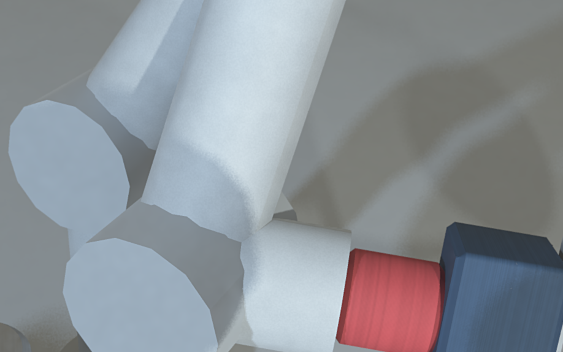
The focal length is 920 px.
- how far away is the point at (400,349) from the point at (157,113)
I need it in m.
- The direct distance between the point at (157,113) and the point at (400,349) works out to 0.165 m.
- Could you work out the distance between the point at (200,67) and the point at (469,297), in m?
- The Euclidean distance from the point at (200,67) to the point at (469,297) measures 0.147 m.
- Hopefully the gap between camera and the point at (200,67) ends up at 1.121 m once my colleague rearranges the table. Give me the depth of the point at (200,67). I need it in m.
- The point at (200,67) is at a depth of 0.384 m.
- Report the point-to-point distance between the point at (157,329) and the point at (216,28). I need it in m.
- Between the point at (157,329) and the point at (216,28), the distance is 0.127 m.
